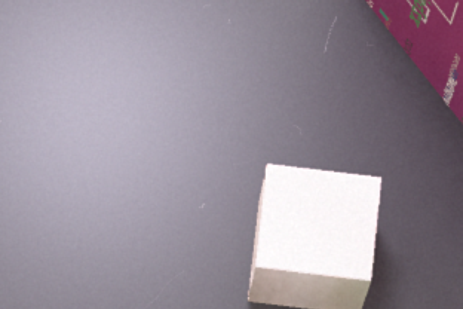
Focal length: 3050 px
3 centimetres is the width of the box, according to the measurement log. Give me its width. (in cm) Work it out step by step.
Actual span = 3.0 cm (your figure)
So the width is 3.0 cm.
